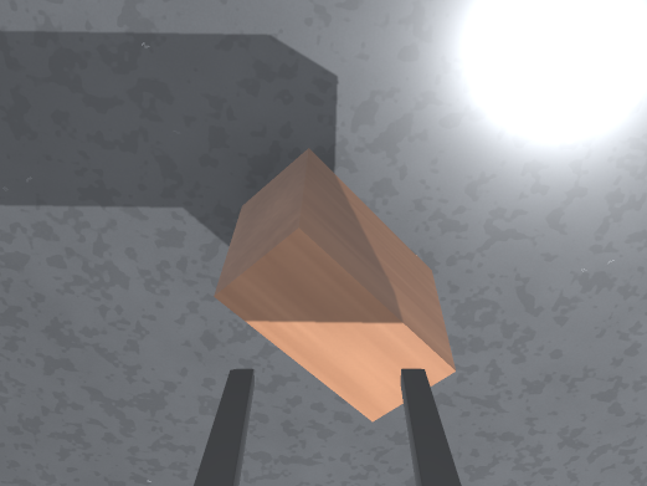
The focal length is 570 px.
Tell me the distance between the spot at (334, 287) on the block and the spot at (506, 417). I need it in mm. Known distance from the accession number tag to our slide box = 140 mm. 165 mm
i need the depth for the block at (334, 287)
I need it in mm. 180 mm
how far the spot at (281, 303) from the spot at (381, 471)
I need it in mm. 180 mm
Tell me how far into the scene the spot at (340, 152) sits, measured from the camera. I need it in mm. 220 mm
